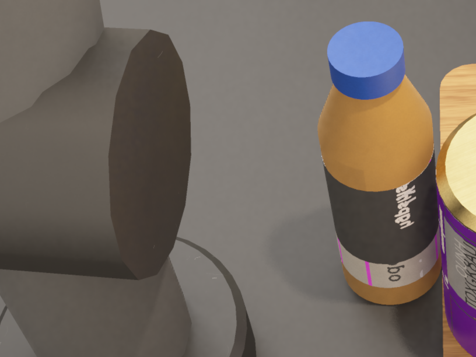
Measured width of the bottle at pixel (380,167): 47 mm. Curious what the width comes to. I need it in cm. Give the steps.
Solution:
Physical size = 4.7 cm (given)
So the width is 4.7 cm.
